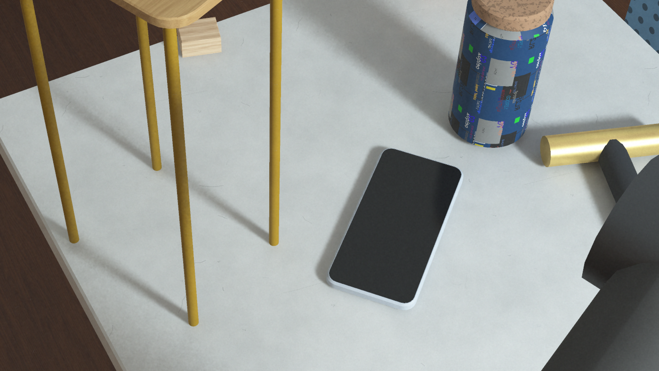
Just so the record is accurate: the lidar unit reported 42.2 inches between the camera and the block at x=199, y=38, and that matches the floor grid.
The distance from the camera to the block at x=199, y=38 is 42.2 inches.
